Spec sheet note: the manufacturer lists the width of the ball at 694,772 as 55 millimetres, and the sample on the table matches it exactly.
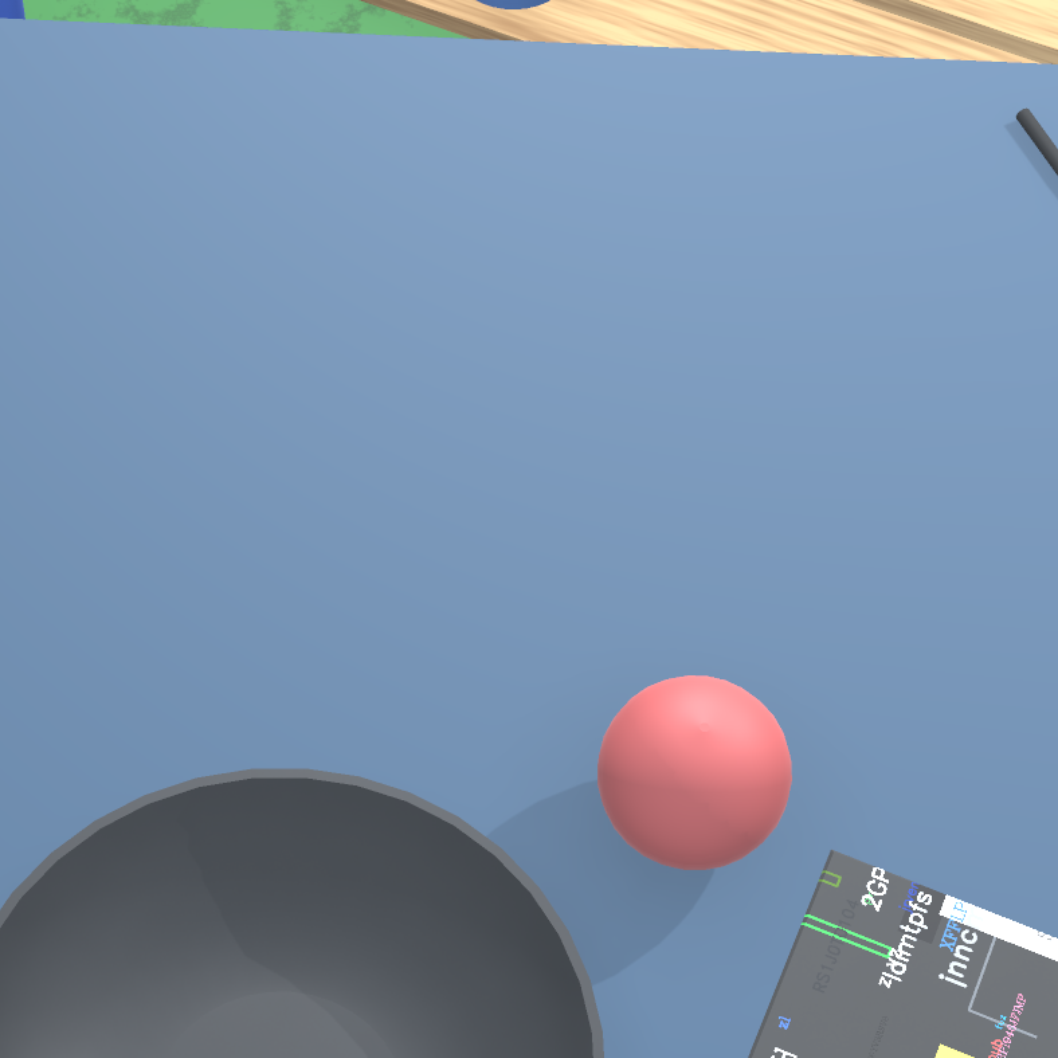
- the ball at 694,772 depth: 824 millimetres
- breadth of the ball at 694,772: 55 millimetres
